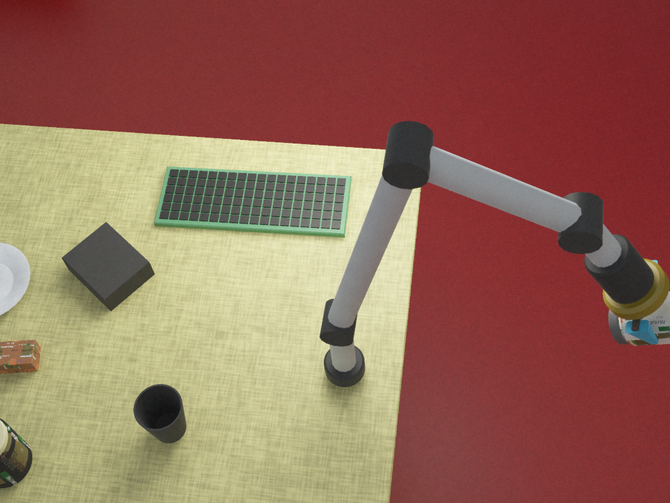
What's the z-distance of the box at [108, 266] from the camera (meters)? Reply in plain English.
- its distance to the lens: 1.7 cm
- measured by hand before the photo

1.7 cm can't be right. It looks like about 1.7 m.

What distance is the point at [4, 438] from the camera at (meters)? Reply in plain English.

About 1.5 m.

